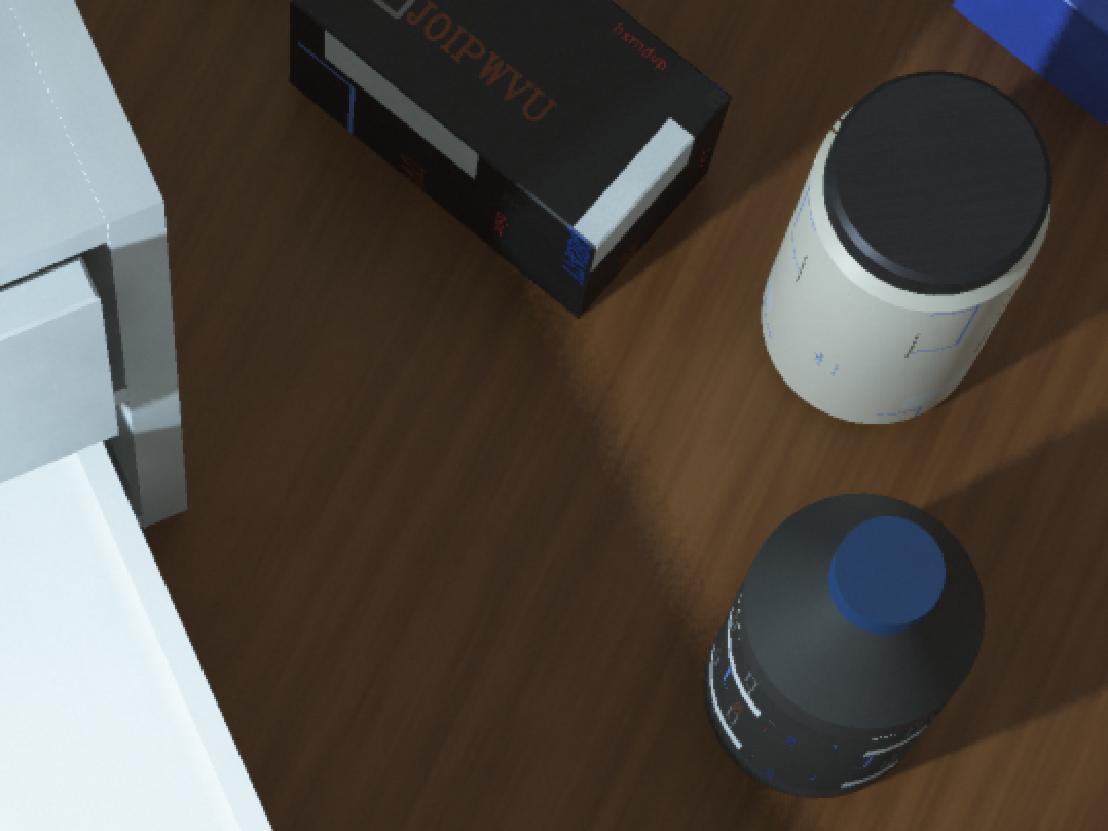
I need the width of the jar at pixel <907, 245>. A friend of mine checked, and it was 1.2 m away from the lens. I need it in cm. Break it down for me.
Depth ≈ 120.0 cm (as stated)
Opposite edges: (803, 196), (1011, 300)
Size in pixels = √((1011 - 803)² + (300 - 196)²) = 233 px
Focal length ≈ 4230 px
Real size = depth × size in pixels / focal length = 120.0 × 233 / 4230 = 6.6 cm
